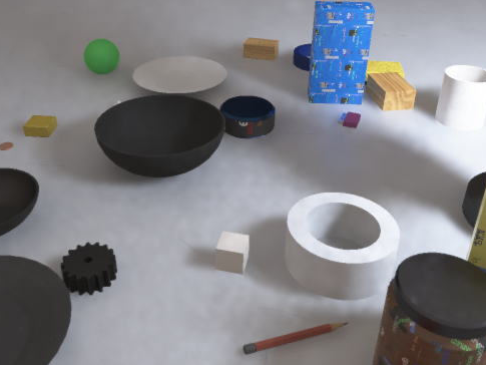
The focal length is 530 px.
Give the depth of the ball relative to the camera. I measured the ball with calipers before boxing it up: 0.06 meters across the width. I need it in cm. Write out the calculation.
True span ≈ 6.0 cm (your figure)
Edges: (86, 64), (116, 49)
Span in pixels = sqrt((116 - 86)^2 + (64 - 49)^2) = 34 px
Distance from the camera = focal length * true span / span in pixels = 530 * 6.0 / 34 = 93.5 cm
